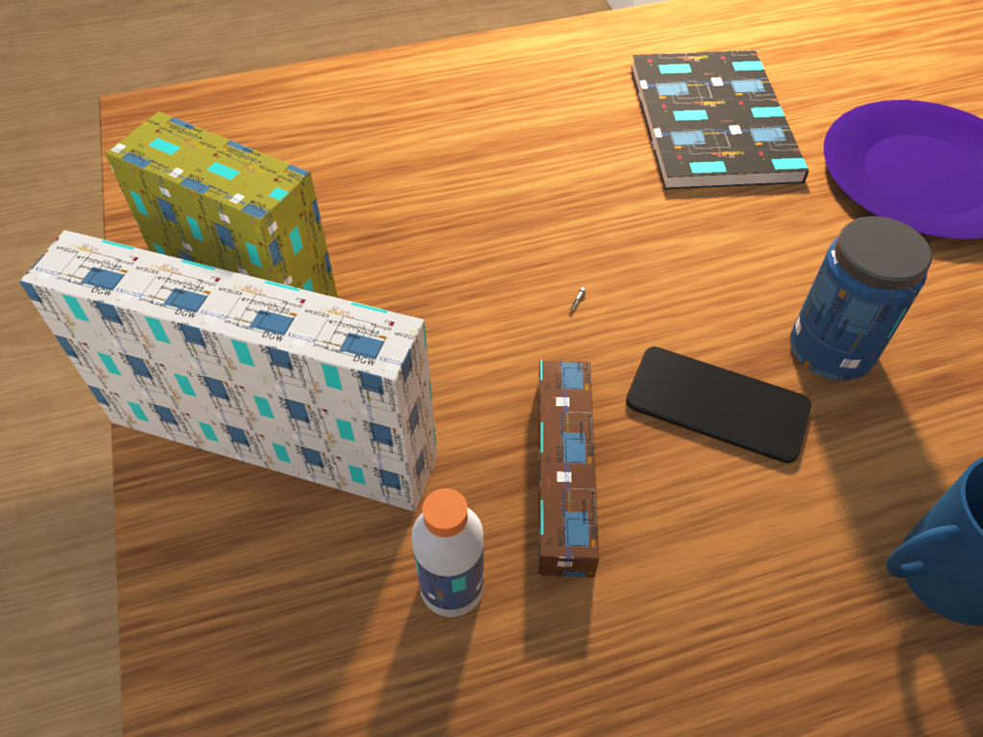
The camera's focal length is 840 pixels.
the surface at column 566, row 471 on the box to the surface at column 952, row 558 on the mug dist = 28.8 centimeters
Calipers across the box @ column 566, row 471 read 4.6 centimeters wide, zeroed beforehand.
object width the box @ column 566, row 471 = 4.6 centimeters
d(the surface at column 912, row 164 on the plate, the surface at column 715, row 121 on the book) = 22.6 centimeters
